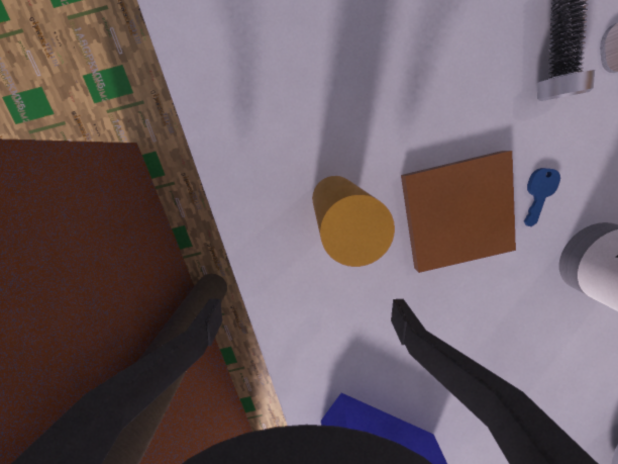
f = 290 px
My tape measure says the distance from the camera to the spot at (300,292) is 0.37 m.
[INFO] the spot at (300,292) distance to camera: 0.37 m.
